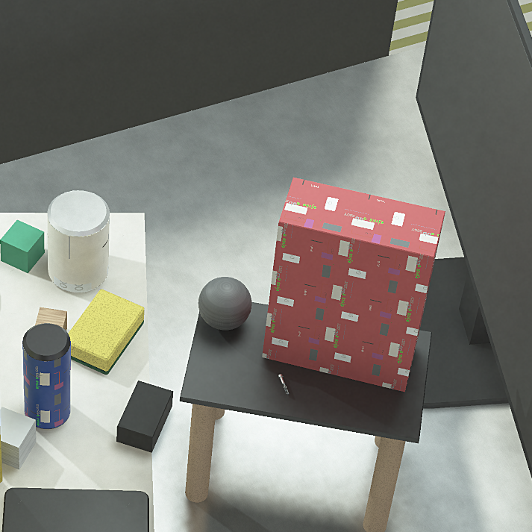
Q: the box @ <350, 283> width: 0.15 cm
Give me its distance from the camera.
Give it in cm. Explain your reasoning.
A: 0.15 cm can't be right, so I'll go by the picture.
Real size ~ 15.3 cm
Endpoints: (273, 267), (425, 301)
Apparent size = sqrt((425 - 273)**2 + (301 - 267)**2) = 156 px
Focal length ~ 1890 px
Distance = focal length * real size / apparent size = 1890 * 15.3 / 156 = 185.4 cm
